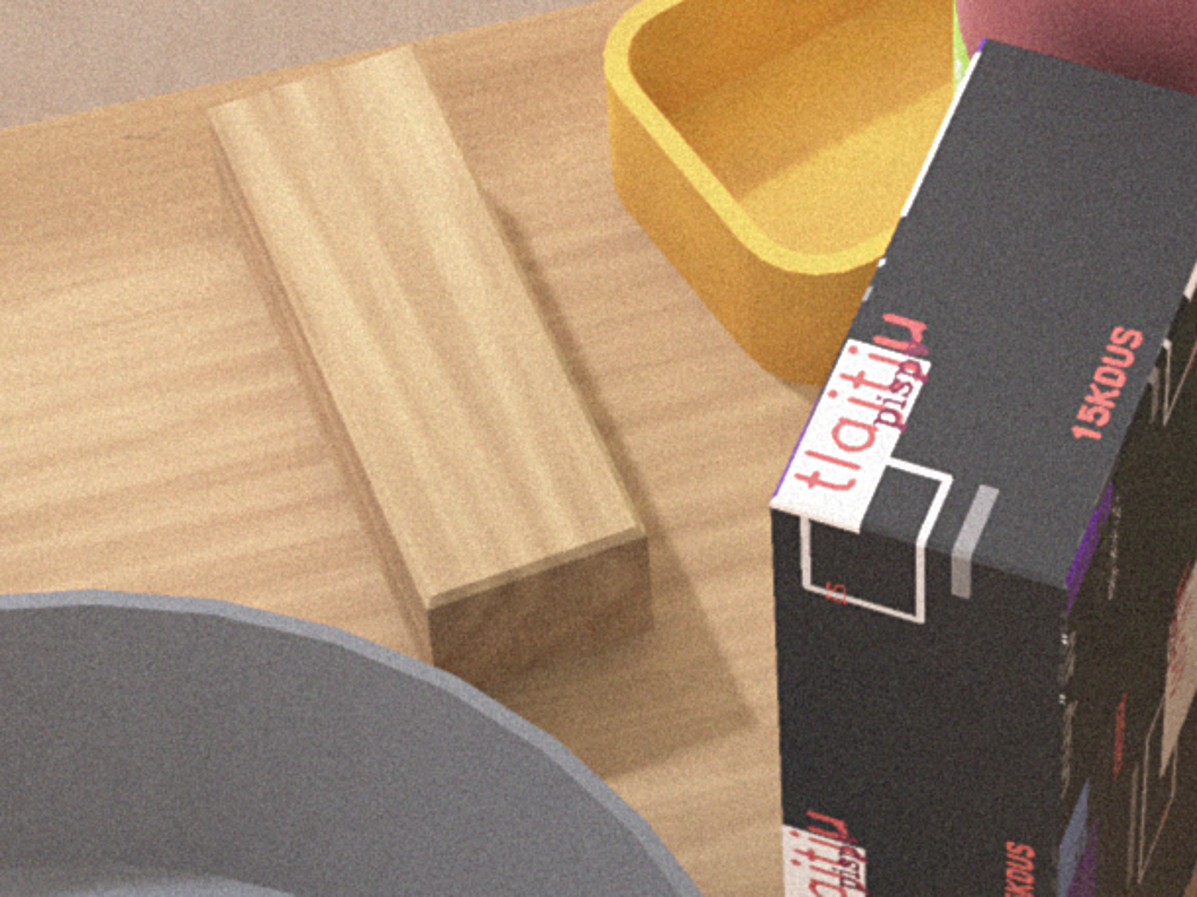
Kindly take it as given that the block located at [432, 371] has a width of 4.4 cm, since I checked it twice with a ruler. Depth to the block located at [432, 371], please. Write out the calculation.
Physical span: about 4.4 cm, as given
Edge pixels: (316, 419), (544, 319)
Apparent span = sqrt((544 - 316)^2 + (419 - 319)^2) = 249 px
Focal length: about 5760 px
Distance from the camera = focal length * physical span / apparent span = 5760 * 4.4 / 249 = 101.8 cm
